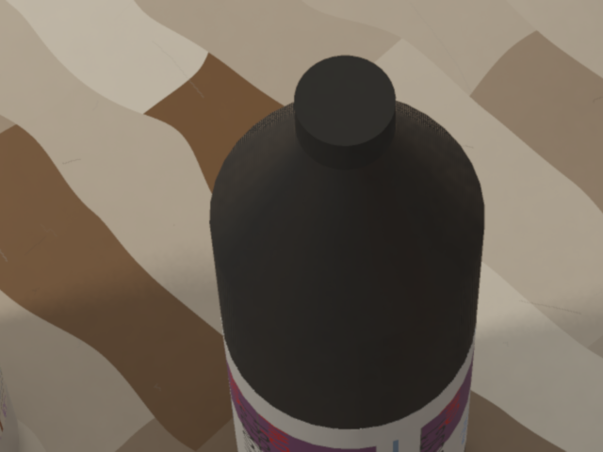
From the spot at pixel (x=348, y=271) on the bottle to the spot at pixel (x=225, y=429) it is 26.6 cm.
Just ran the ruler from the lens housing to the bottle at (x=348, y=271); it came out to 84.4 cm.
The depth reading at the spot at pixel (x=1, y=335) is 111.7 cm.
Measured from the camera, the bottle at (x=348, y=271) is 84.4 cm away.
